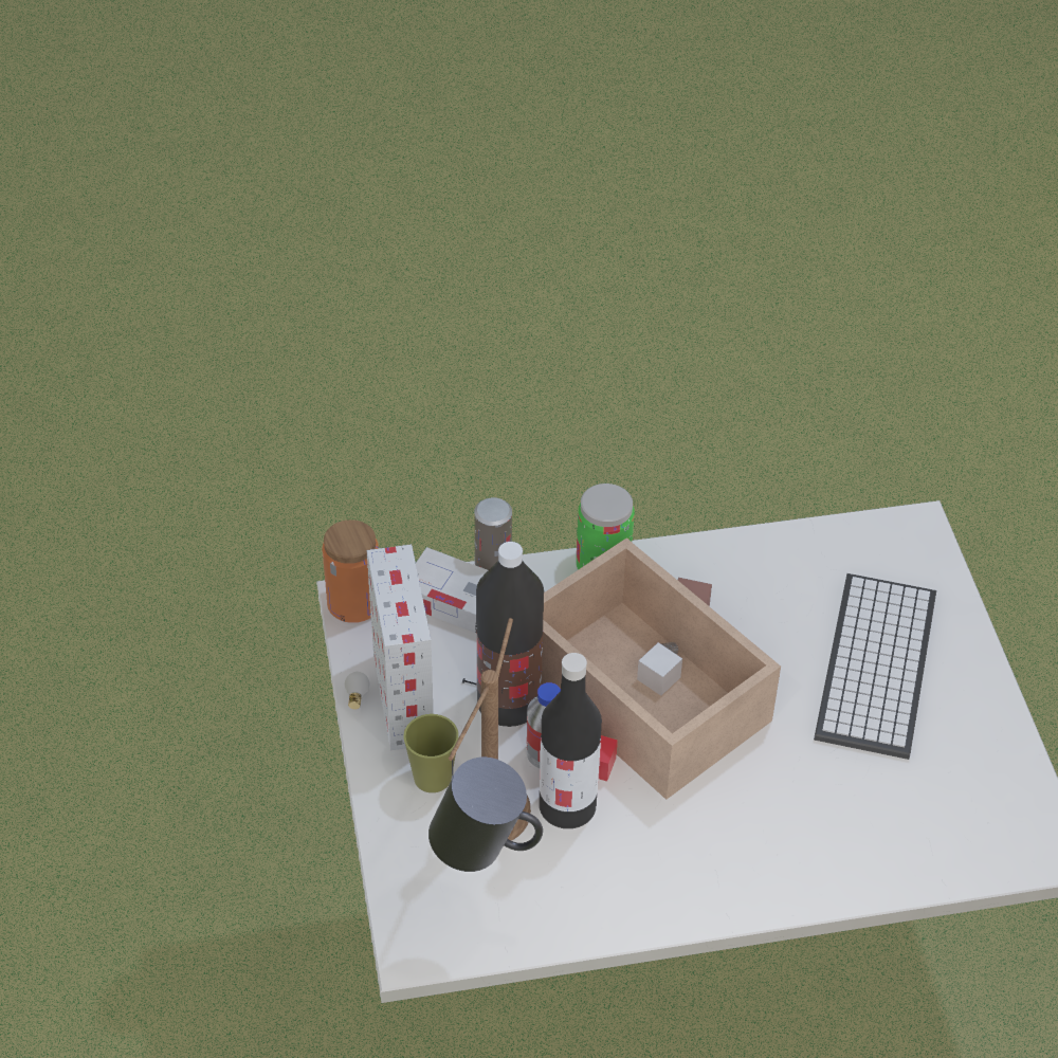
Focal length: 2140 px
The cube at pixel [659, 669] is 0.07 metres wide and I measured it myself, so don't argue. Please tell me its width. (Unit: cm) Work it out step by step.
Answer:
True span = 7.0 cm (from the question)
There's nothing to calculate: the width is 7.0 cm.
